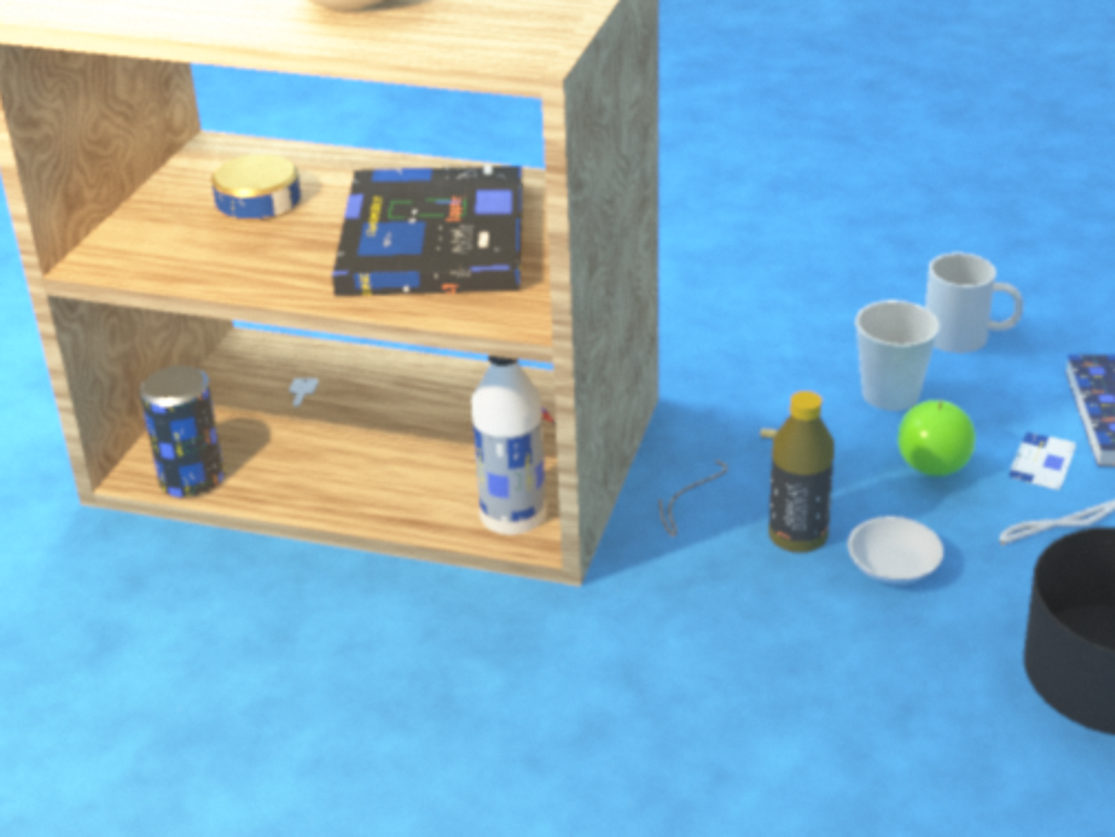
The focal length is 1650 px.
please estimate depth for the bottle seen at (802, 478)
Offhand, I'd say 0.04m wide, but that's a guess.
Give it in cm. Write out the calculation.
Physical size ≈ 5.7 cm
Endpoints: (771, 471), (830, 473)
Size in the image = sqrt((830 - 771)^2 + (473 - 471)^2) = 59 px
Depth = focal length * physical size / size in the image = 1650 * 5.7 / 59 = 159.4 cm
